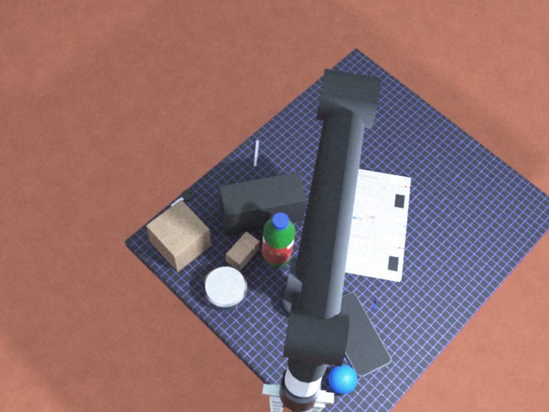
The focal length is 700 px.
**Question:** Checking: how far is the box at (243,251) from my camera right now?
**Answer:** Looks like 138.9 cm.

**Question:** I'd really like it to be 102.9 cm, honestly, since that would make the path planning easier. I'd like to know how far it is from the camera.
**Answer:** Its depth is about 138.9 cm.

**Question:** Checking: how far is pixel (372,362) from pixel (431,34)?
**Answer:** Roughly 175.7 cm.

